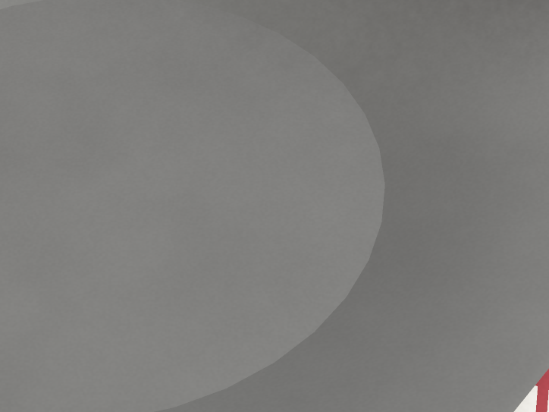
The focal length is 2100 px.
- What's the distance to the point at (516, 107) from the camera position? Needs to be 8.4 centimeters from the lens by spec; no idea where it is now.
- 44.7 centimeters
